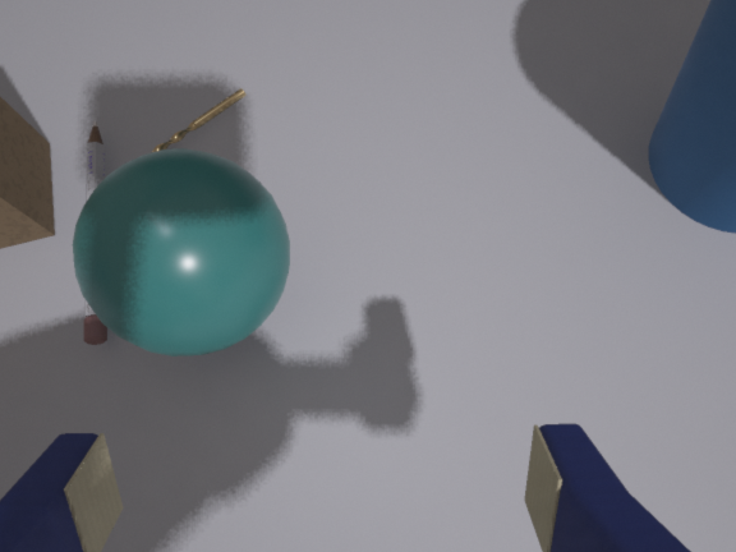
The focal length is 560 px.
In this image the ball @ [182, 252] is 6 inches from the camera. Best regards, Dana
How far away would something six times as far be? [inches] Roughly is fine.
36
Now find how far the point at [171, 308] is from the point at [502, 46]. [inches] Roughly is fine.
7
